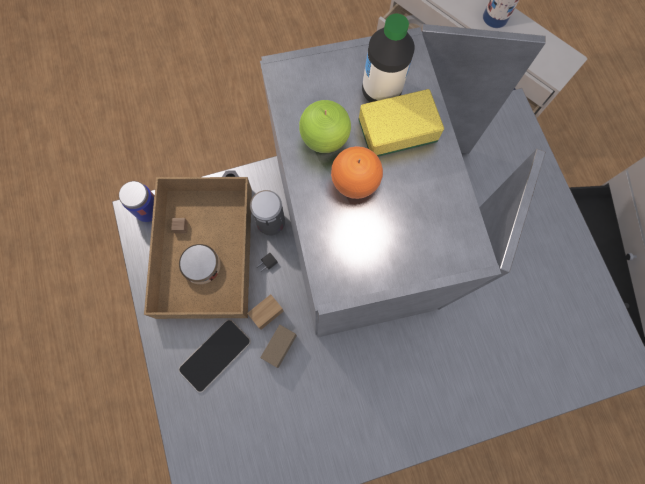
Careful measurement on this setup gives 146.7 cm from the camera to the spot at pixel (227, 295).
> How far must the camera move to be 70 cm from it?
76.7 cm
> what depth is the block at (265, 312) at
about 139.8 cm
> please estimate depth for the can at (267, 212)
about 136.6 cm
